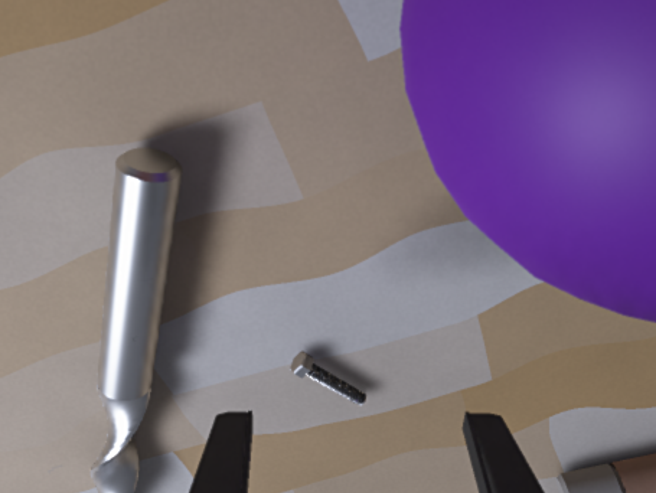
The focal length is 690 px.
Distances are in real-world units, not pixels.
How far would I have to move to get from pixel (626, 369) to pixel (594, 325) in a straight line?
Roughly 1.6 cm
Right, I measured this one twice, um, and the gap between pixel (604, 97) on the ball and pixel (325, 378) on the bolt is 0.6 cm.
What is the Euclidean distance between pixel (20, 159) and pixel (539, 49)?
Roughly 9.2 cm
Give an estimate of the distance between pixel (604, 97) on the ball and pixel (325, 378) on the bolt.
That 0.6 cm doesn't fit this picture. I'd estimate 10 cm.
